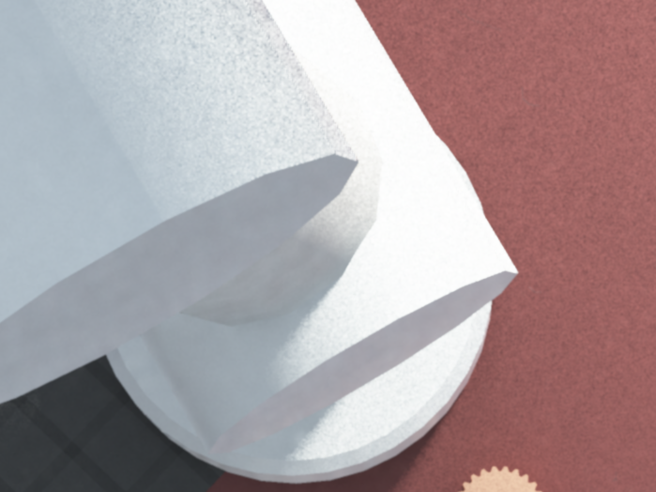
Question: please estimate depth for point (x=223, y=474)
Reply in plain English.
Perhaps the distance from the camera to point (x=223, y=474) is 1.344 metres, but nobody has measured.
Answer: 1.02 metres or so.

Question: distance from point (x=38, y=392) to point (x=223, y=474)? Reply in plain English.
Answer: About 0.062 metres.

